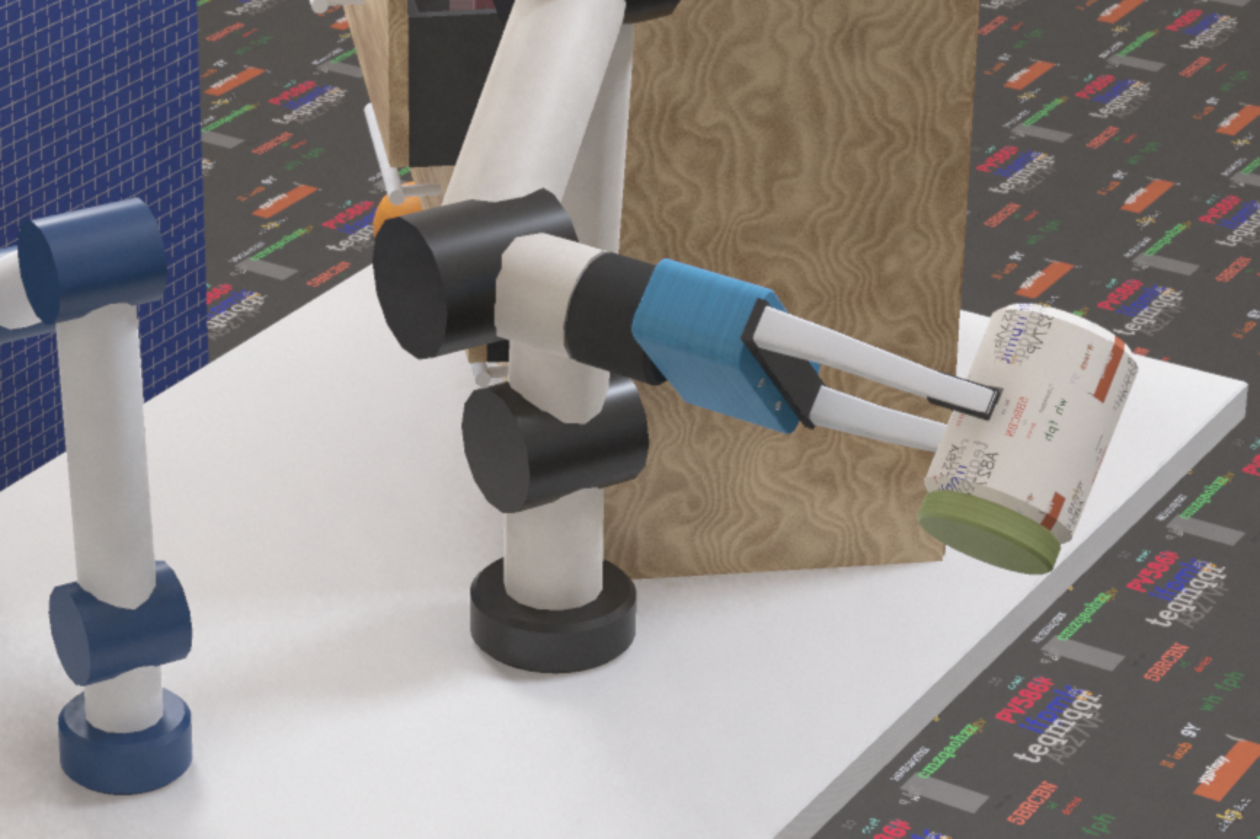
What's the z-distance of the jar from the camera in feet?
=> 5.8ft
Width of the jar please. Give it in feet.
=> 0.2ft
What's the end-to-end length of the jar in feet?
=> 0.4ft
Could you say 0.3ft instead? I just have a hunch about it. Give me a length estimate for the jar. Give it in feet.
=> 0.4ft
